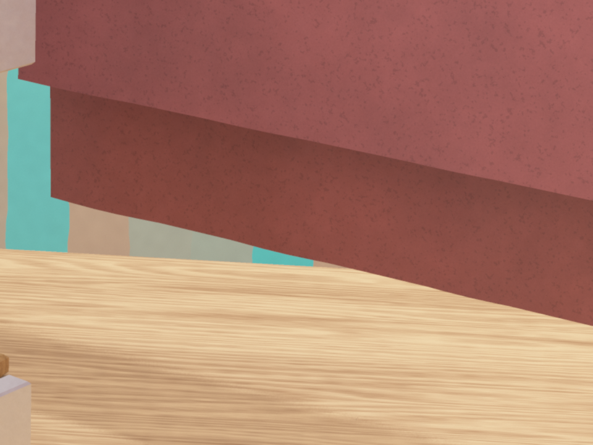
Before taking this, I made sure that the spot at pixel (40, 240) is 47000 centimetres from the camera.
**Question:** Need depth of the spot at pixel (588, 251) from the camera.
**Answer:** 96.5 centimetres.

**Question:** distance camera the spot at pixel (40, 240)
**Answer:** 47000 centimetres can't be right. It looks like about 163.7 centimetres.

